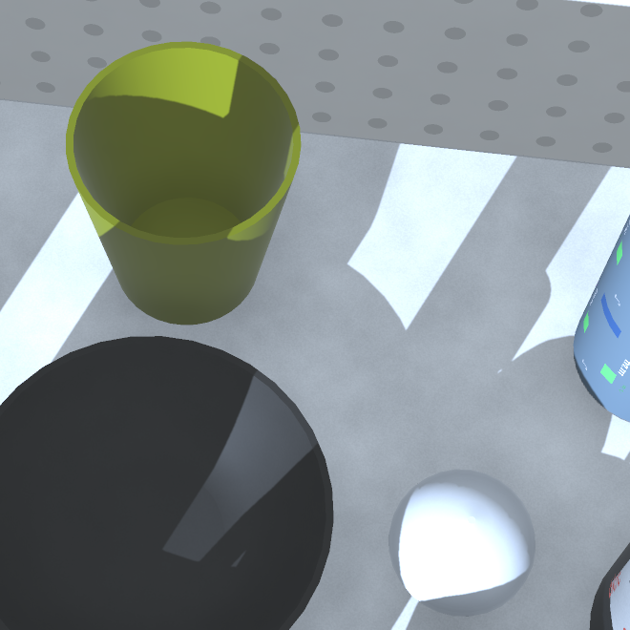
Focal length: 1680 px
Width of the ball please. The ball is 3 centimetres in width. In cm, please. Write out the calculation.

Real size = 3.0 cm (your figure)
So the width is 3.0 cm.
